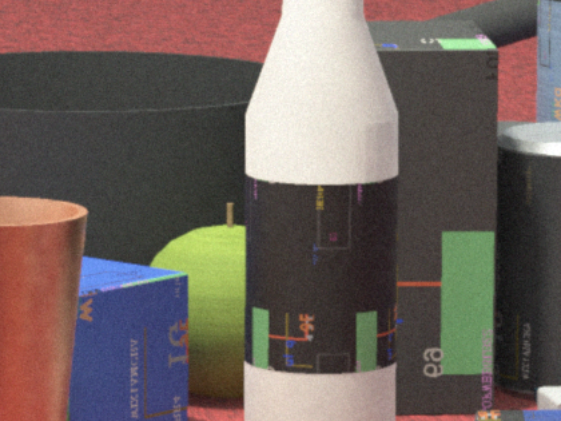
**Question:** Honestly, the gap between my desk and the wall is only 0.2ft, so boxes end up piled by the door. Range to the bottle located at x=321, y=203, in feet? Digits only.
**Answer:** 6.6

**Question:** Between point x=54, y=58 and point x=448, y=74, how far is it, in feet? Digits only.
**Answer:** 1.1

